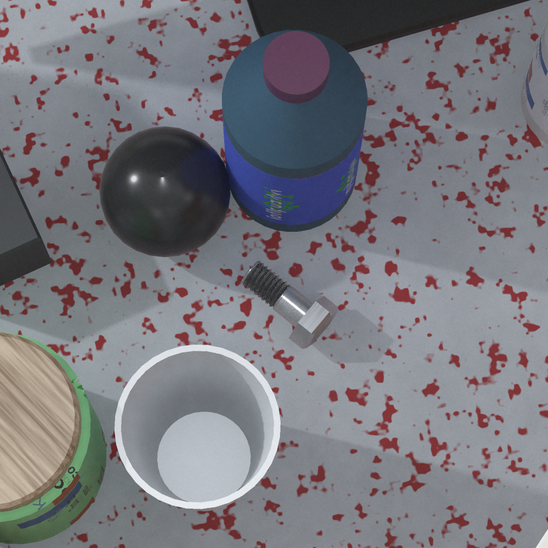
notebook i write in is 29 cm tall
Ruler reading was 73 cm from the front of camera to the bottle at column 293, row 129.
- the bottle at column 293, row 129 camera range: 73 cm
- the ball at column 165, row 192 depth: 78 cm
